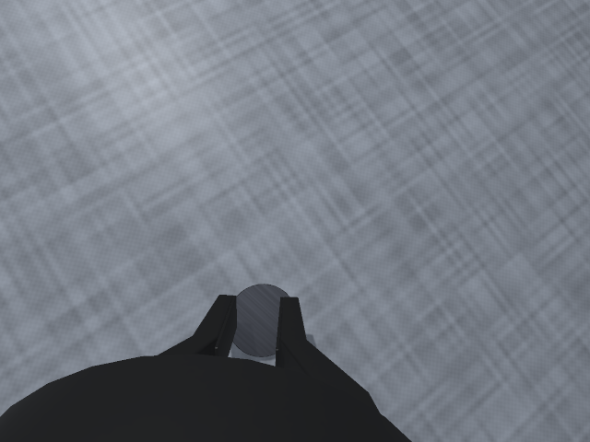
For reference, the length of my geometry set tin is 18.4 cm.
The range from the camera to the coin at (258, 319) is 11.3 cm.
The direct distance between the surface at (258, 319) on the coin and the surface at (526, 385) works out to 10.3 cm.
